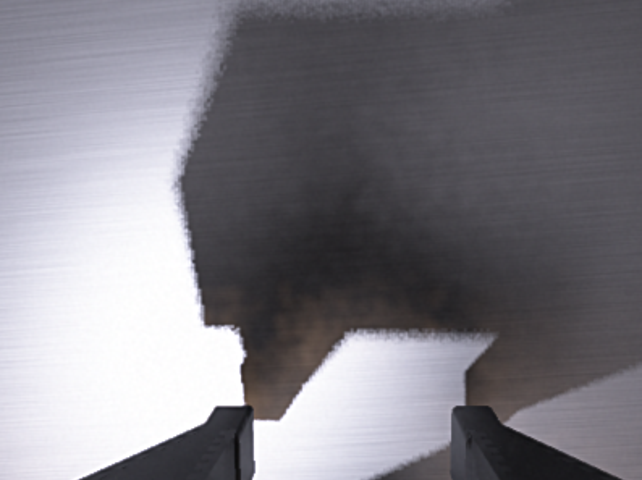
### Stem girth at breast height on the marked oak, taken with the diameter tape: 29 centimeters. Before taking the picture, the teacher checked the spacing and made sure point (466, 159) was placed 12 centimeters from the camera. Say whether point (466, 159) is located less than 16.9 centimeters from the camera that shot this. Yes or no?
Yes.

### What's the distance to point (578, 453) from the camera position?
The camera is 14 centimeters from point (578, 453).

